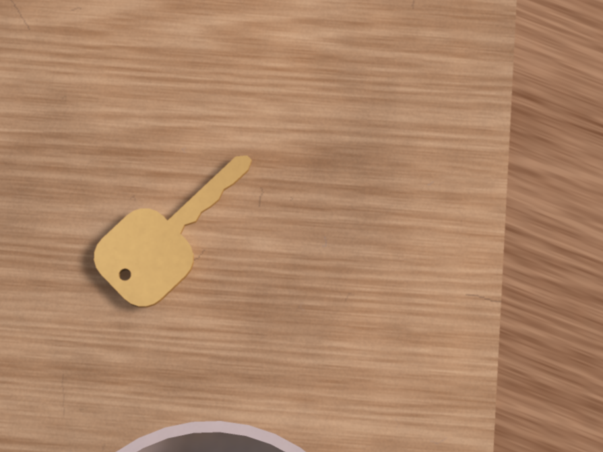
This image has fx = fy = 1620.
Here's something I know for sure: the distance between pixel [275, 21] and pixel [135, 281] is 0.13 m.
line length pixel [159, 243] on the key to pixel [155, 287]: 0.02 m
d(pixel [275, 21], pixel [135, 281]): 0.13 m
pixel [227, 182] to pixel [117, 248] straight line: 0.05 m
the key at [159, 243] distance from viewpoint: 0.69 m
